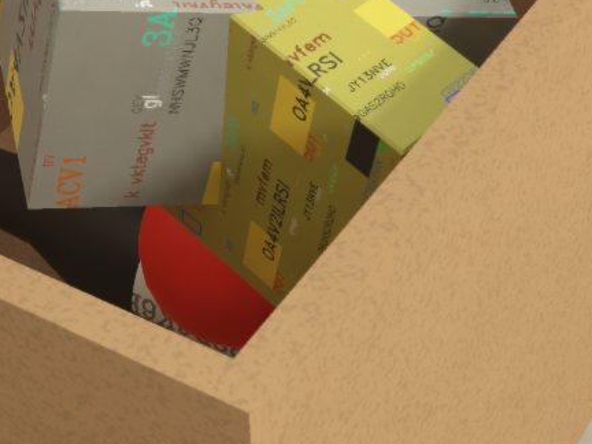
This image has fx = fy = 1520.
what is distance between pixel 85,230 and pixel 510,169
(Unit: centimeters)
23.2 cm
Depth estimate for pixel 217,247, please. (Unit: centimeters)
43.9 cm
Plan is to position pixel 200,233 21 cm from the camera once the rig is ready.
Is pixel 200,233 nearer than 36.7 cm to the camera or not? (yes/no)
no
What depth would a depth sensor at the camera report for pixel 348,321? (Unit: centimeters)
29.9 cm
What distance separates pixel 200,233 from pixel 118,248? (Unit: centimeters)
11 cm
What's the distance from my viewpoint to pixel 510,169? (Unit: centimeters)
35.8 cm
